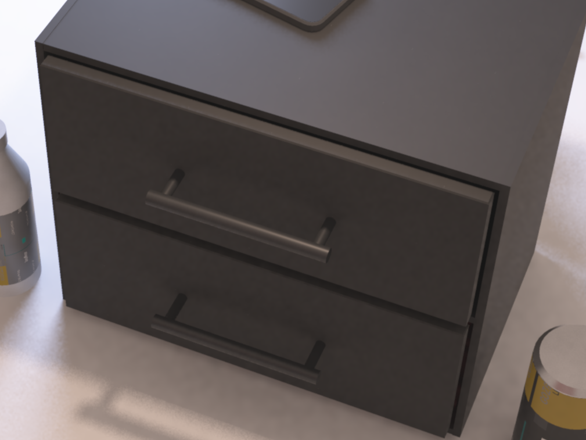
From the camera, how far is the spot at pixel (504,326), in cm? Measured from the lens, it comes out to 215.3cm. 215.3cm.
